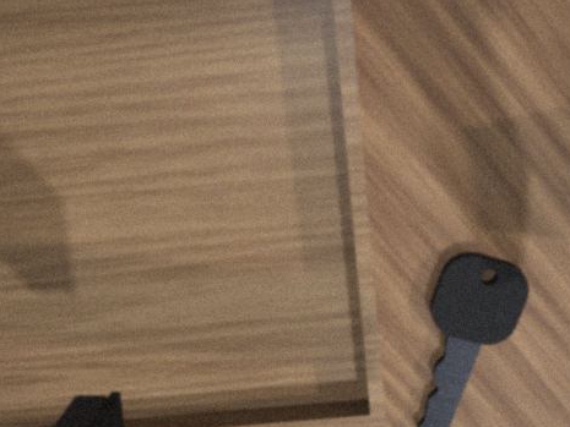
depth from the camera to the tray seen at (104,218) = 16 cm
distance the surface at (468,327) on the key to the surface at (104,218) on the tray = 8.8 cm
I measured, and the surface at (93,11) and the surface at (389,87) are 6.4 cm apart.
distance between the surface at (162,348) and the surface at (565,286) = 9.8 cm
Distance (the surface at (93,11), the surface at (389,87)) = 6.4 cm
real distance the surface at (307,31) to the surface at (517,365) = 9.6 cm
